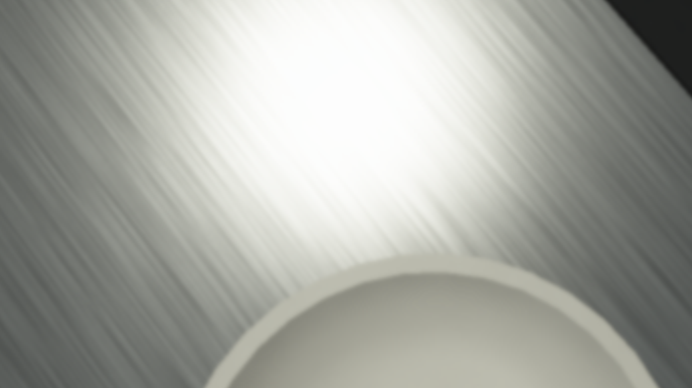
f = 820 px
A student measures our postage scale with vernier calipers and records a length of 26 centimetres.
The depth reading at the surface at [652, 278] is 14 centimetres.
